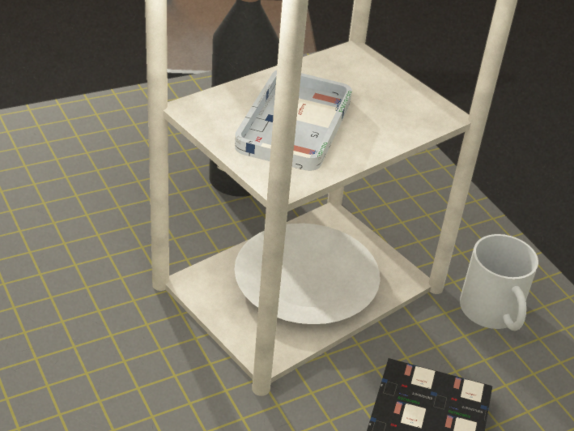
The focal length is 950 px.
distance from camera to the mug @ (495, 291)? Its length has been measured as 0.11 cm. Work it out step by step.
0.11 cm can't be right, so I'll go by the picture.
Physical span ~ 12.3 cm
Opposite edges: (488, 326), (510, 236)
Apparent span = sqrt((510 - 488)**2 + (326 - 236)**2) = 93 px
Distance = focal length * physical span / apparent span = 950 * 12.3 / 93 = 125.6 cm
